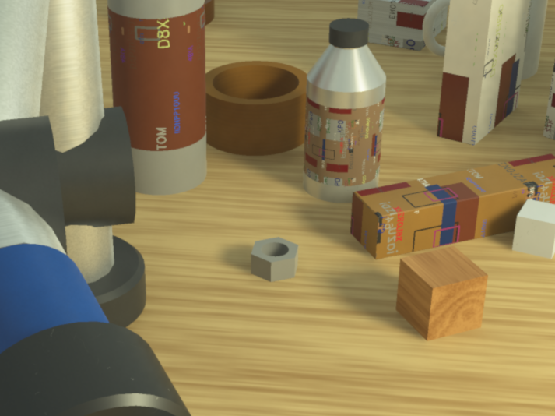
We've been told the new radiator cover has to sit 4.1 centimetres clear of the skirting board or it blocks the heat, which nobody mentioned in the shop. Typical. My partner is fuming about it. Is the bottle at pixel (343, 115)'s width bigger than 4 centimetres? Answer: Yes.
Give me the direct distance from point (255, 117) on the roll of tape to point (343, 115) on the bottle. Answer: Around 11.5 centimetres, point to point.
